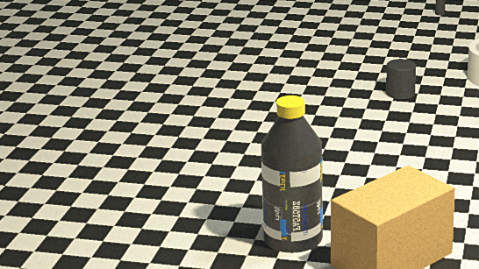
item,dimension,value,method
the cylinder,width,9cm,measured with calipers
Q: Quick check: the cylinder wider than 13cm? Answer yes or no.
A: no
